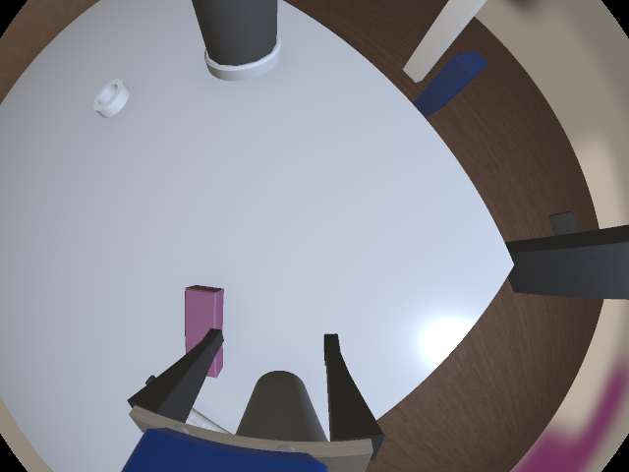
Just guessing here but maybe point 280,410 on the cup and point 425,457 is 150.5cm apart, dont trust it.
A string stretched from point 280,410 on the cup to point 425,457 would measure 207cm.
